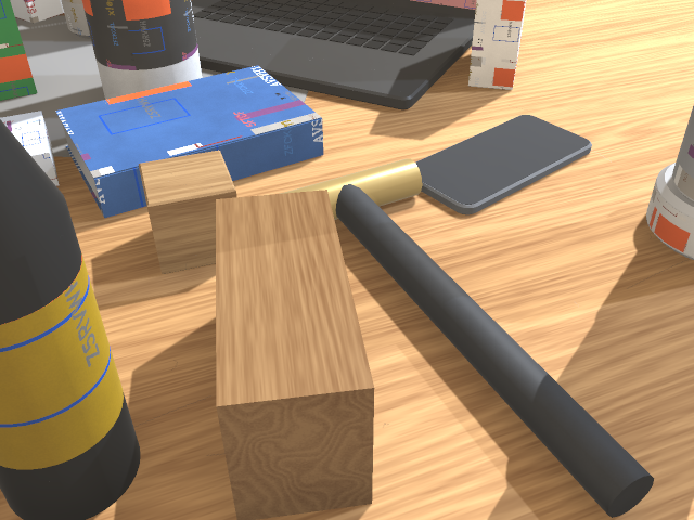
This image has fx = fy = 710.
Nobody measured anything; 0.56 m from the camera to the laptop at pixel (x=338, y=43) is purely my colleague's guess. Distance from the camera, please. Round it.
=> 0.71 m.
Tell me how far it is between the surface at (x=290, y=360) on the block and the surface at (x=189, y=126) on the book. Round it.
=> 0.3 m.
